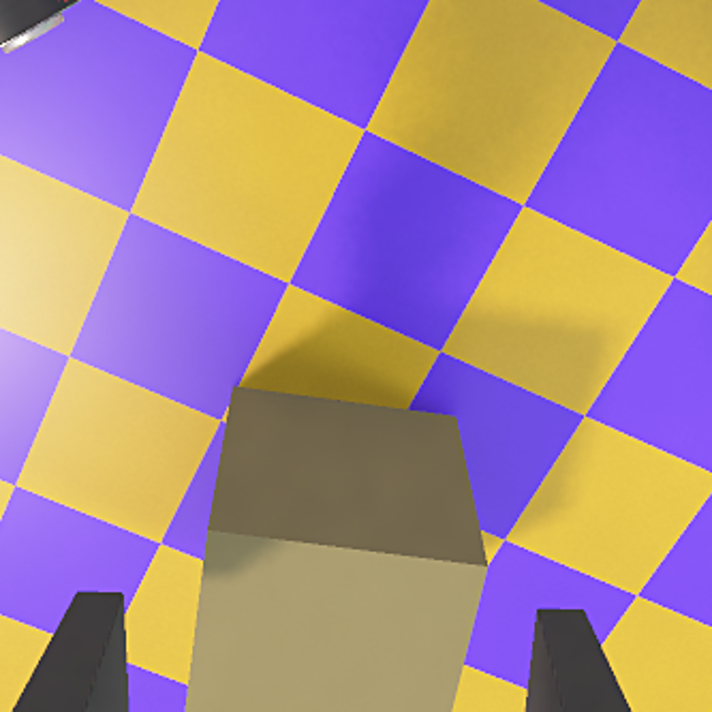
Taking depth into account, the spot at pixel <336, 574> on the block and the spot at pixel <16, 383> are 6.8 cm apart.
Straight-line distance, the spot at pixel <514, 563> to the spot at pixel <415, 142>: 7.6 cm.
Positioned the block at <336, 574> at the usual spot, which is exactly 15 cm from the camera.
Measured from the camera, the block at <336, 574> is 15 cm away.
